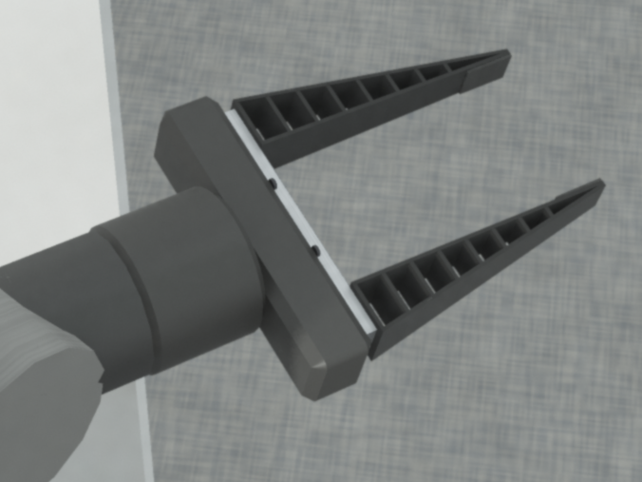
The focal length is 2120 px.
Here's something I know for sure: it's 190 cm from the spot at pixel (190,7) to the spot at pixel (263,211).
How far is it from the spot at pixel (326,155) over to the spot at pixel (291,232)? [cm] 171.1
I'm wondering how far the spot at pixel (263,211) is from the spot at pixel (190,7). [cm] 190
